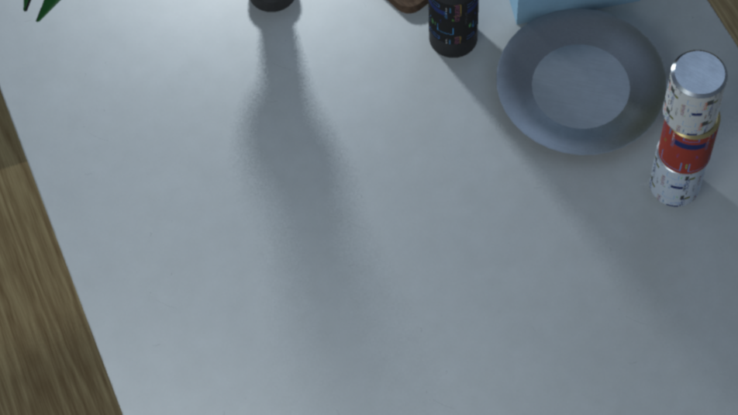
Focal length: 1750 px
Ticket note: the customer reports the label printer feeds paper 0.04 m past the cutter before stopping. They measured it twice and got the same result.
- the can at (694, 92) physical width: 0.07 m
